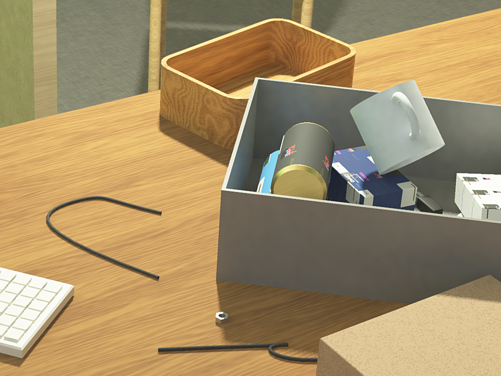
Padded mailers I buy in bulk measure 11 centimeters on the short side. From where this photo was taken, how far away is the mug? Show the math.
True size ≈ 8.5 cm
Edge pixels: (364, 142), (429, 111)
Size in the image = √((429 − 364)² + (142 − 111)²) = 72 px
Focal length ≈ 1370 px
Distance = focal length × true size ÷ size in the image = 1370 × 8.5 ÷ 72 = 161.7 cm
